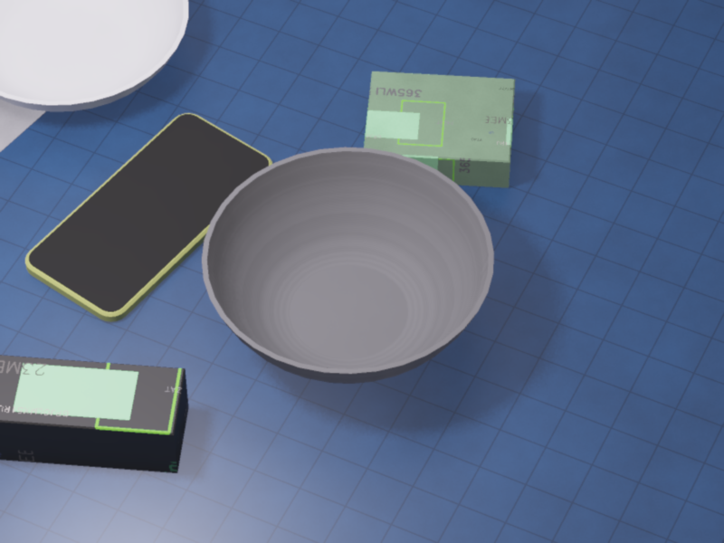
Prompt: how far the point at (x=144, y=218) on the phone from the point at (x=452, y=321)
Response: 0.2 m

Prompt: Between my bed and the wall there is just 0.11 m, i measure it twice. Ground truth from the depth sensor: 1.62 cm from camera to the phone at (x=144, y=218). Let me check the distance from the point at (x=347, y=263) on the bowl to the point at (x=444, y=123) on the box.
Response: 0.11 m

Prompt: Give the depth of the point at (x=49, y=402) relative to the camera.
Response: 1.5 m

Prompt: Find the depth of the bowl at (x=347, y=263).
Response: 1.61 m

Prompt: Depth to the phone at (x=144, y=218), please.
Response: About 1.62 m, going by the photo. Is 1.62 cm a typo?

